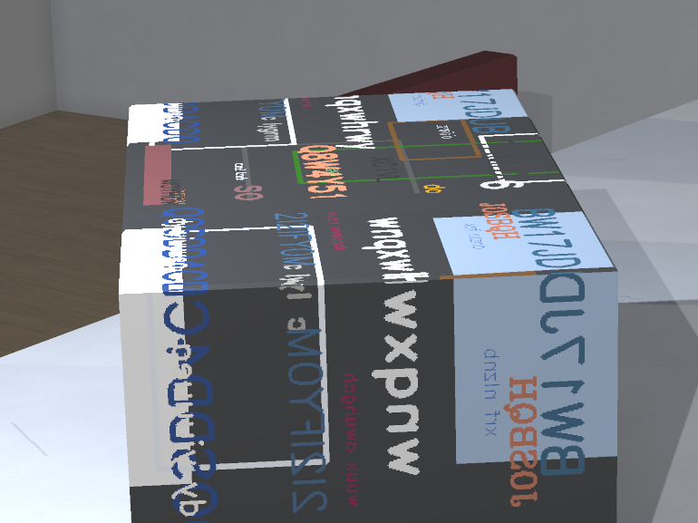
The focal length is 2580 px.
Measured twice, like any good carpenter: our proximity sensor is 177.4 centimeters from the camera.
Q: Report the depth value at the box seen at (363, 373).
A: 48.8 centimeters
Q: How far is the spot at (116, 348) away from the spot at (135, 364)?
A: 19.7 centimeters
